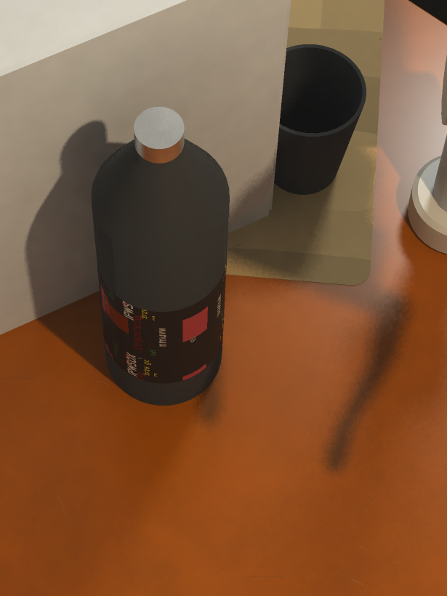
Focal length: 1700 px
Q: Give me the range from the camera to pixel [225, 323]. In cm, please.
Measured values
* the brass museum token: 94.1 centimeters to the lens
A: 129.5 centimeters.
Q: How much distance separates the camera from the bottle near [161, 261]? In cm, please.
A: 106.2 centimeters.
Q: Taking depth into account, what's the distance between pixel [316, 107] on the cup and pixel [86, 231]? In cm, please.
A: 23.6 centimeters.
